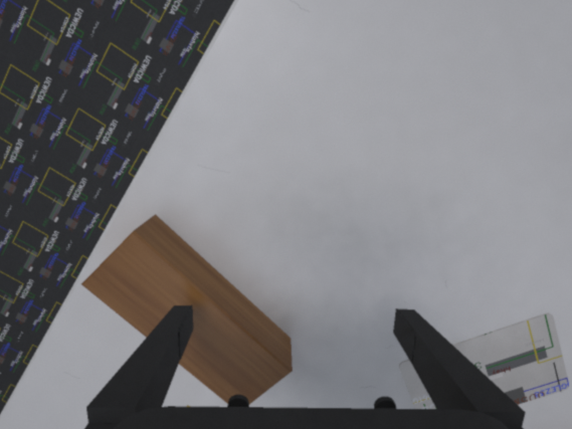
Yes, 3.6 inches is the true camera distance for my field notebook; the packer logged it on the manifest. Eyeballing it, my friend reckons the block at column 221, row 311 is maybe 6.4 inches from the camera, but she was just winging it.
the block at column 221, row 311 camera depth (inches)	5.8
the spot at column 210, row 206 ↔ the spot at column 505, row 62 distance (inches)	5.8
